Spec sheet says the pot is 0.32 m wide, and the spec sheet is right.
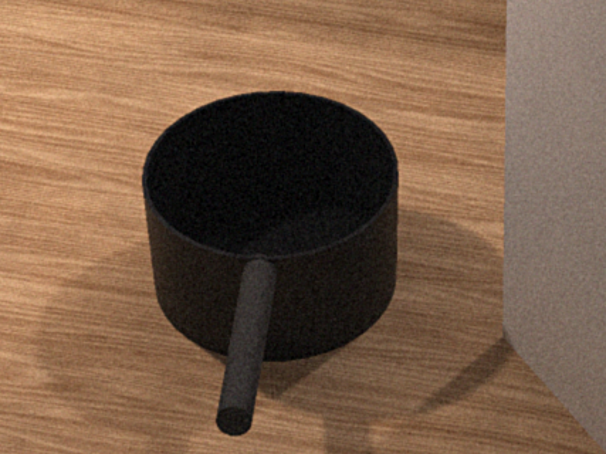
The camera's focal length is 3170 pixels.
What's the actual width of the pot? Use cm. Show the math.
Real span ≈ 32.0 cm, as given
Answer: 32.0 cm
